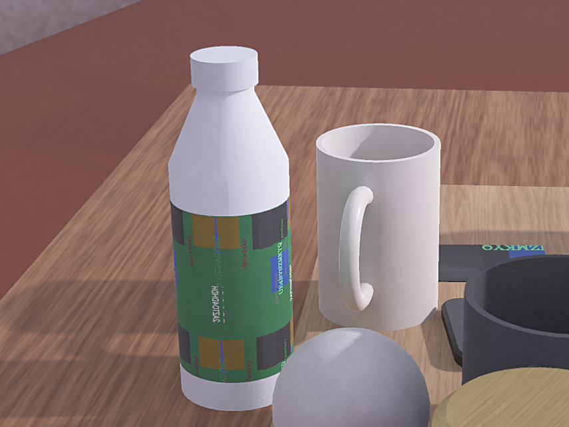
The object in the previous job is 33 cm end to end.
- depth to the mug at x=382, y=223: 68 cm
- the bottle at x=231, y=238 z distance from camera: 60 cm
